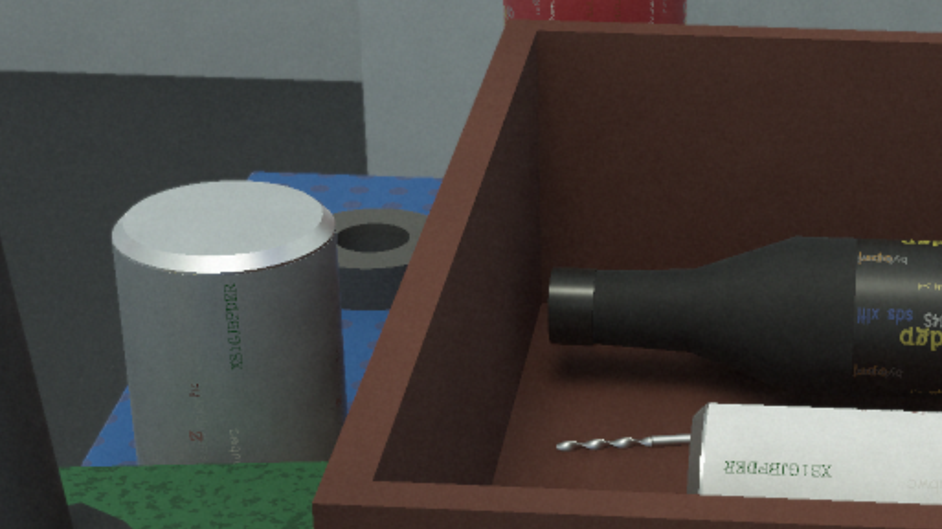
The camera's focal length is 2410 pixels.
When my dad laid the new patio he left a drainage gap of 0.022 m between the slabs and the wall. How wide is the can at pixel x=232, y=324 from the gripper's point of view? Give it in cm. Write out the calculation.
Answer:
Depth ~ 80.3 cm
Endpoints: (123, 331), (339, 317)
Apparent size = sqrt((339 - 123)**2 + (331 - 317)**2) = 216 px
True size = depth * apparent size / focal length = 80.3 * 216 / 2410 = 7.2 cm
